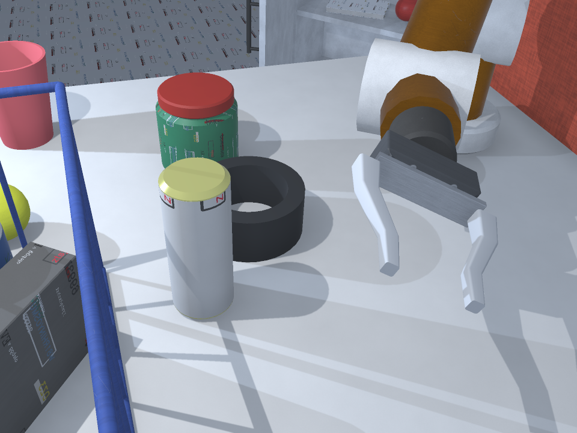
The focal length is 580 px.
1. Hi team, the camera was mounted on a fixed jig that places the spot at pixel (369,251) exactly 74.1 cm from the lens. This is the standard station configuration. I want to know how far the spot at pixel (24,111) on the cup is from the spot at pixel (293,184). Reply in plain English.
Between the spot at pixel (24,111) on the cup and the spot at pixel (293,184), the distance is 41.8 cm.
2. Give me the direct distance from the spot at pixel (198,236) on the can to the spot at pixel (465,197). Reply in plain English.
The spot at pixel (198,236) on the can and the spot at pixel (465,197) are 25.5 cm apart.
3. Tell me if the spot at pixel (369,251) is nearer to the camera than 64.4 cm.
No
